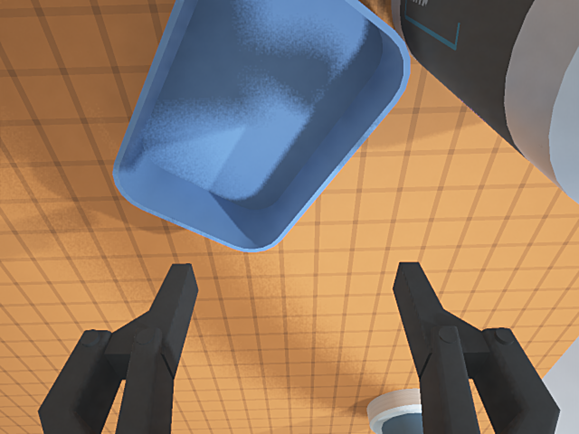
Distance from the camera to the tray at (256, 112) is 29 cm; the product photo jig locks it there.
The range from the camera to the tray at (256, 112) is 29 cm.
